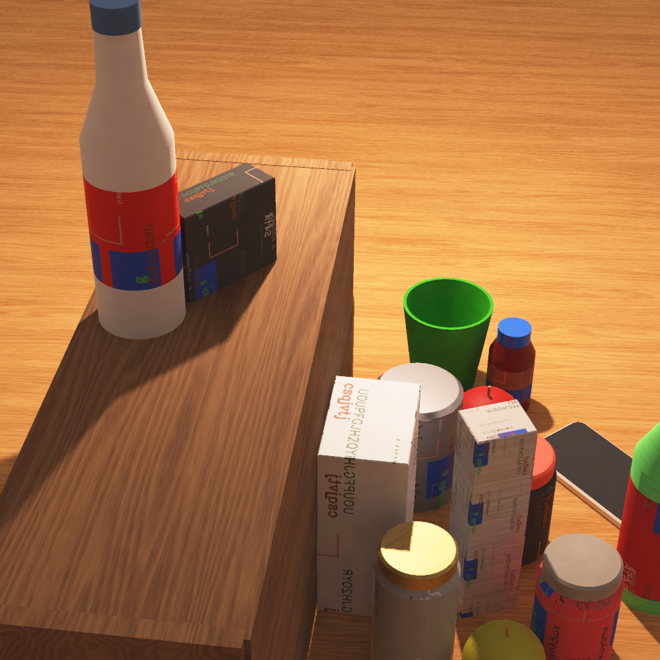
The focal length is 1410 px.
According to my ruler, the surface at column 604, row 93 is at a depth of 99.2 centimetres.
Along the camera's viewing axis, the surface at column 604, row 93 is 99.2 centimetres out.
